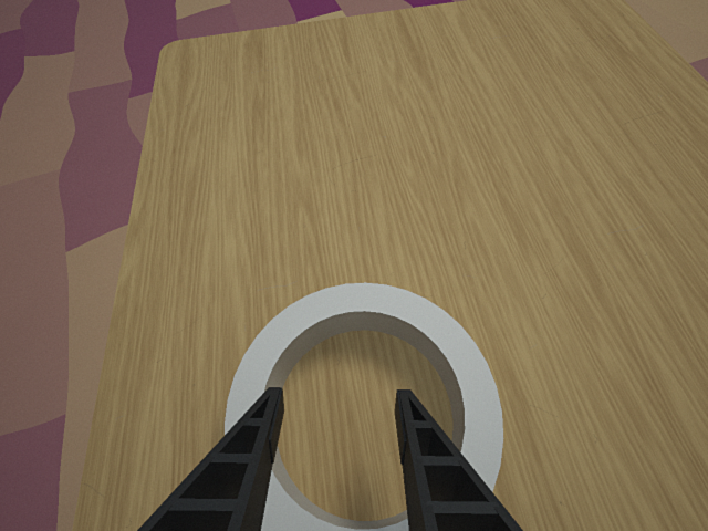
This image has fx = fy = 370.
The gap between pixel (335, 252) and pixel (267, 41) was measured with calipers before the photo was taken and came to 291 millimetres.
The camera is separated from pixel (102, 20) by 454 millimetres.
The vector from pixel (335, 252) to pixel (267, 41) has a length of 291 millimetres.
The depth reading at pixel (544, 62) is 369 millimetres.
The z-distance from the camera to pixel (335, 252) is 271 millimetres.
